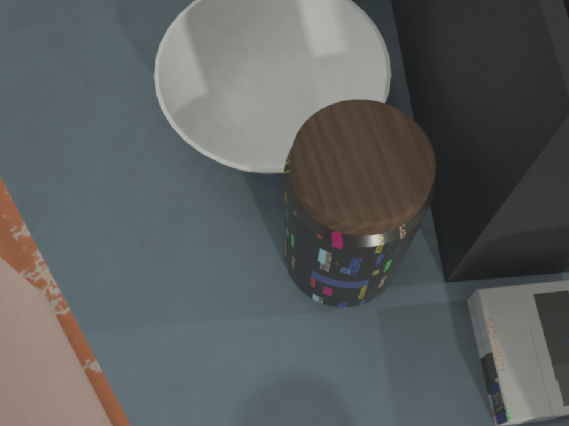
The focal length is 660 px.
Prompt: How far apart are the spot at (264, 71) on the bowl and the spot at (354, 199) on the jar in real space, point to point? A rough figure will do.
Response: 0.23 metres.

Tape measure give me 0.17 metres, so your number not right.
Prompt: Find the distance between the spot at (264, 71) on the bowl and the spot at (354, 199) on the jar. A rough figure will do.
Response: 0.17 metres.

